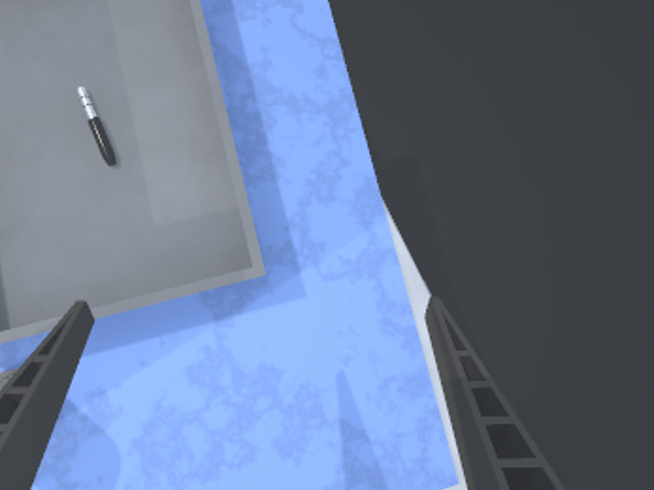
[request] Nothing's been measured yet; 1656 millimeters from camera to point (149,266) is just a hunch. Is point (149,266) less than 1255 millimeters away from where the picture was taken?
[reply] Yes
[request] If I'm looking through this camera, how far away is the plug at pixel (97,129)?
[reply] 331 millimeters
